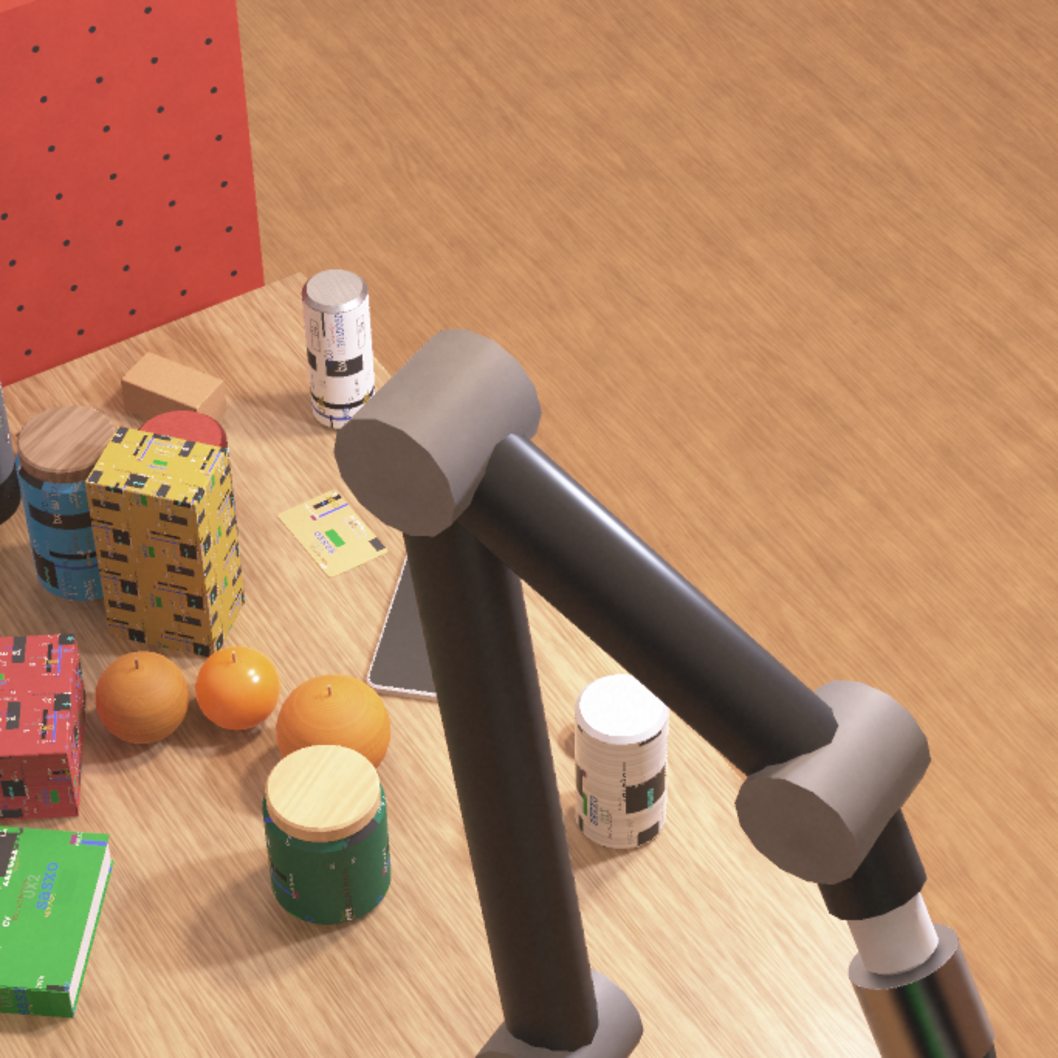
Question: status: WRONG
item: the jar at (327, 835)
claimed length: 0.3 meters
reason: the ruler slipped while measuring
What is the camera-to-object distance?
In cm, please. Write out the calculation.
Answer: Real size ≈ 12.6 cm
Edges: (317, 745), (337, 922)
Size in the image = √((337 - 317)² + (922 - 745)²) = 178 px
Focal length ≈ 3080 px
Depth = focal length · real size / size in the image = 3080 · 12.6 / 178 = 218.0 cm
